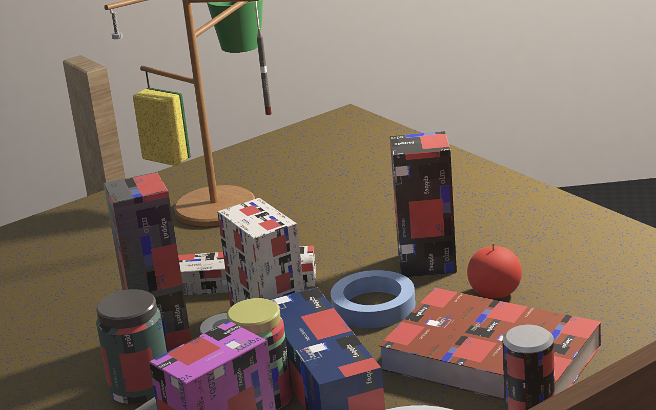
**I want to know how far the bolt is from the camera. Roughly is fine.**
1.8 meters

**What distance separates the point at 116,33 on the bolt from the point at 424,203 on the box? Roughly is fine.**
0.5 meters

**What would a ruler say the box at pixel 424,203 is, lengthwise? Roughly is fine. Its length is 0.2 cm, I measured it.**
I think there's been a mix-up: it looks like 0.2 meters, not 0.2 cm.

